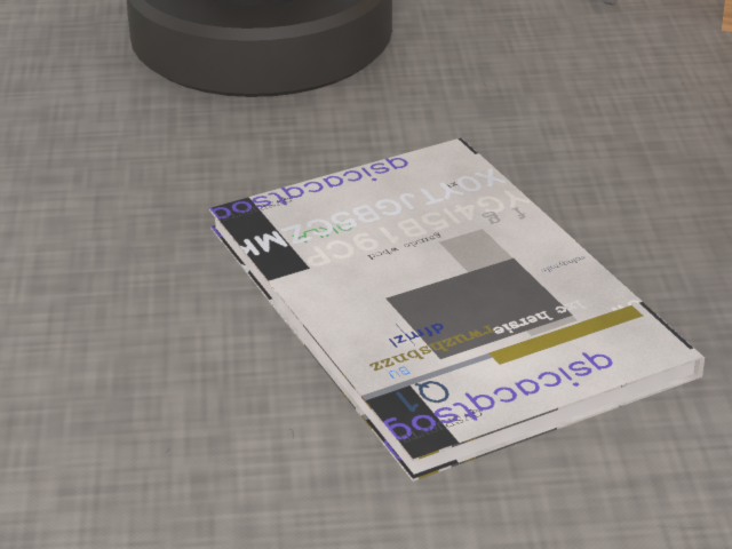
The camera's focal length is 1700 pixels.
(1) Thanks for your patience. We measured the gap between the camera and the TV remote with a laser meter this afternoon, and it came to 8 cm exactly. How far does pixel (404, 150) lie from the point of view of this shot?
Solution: Approx. 74 cm
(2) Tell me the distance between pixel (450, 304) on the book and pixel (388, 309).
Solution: Approx. 2 cm
